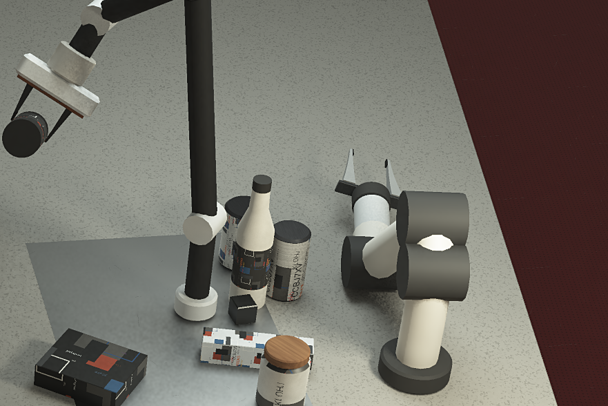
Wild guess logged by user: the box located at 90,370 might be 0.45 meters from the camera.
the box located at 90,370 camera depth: 3 meters
